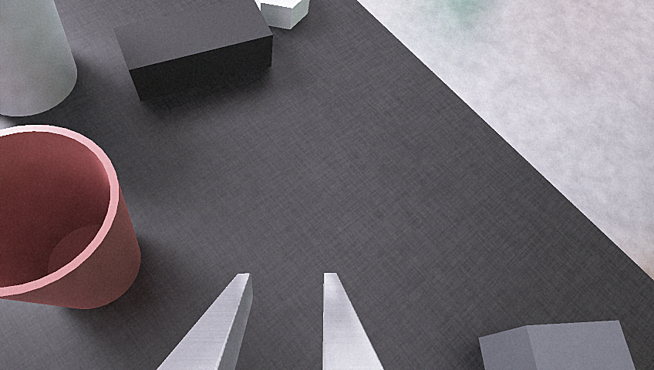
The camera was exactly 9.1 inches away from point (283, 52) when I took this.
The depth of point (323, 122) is 8.5 inches.
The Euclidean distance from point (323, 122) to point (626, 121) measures 43.6 inches.
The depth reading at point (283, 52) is 9.1 inches.
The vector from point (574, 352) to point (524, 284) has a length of 1.9 inches.
